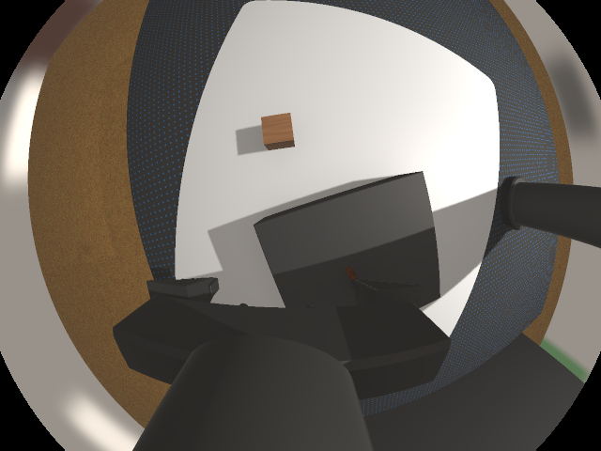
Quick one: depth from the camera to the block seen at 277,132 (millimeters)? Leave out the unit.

172

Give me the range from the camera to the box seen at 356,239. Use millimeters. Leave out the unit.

160

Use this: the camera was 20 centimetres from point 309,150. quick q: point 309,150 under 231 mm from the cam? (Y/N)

Y

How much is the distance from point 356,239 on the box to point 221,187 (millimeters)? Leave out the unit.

149

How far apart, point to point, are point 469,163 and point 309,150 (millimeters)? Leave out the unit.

218

